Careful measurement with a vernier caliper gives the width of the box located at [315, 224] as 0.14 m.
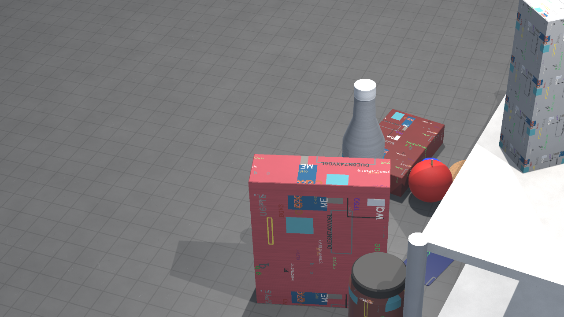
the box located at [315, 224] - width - 0.14 m
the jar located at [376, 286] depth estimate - 0.86 m
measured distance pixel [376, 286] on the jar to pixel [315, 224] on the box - 0.11 m
